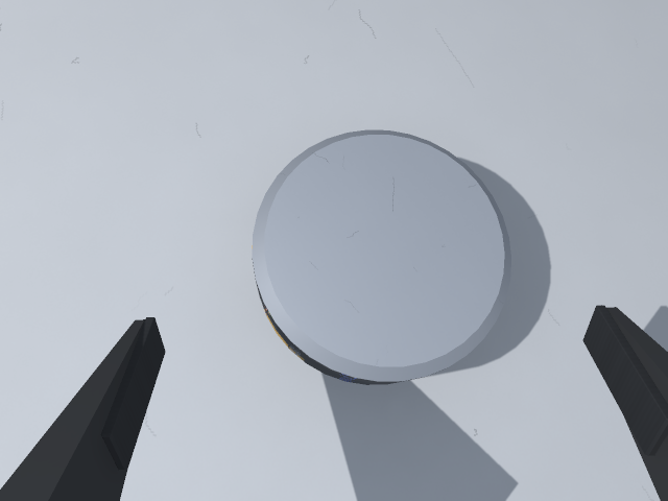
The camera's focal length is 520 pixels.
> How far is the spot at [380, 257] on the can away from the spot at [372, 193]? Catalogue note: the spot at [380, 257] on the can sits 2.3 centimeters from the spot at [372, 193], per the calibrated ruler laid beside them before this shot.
Straight line: 2.3 centimeters.
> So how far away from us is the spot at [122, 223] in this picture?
20.7 centimeters.
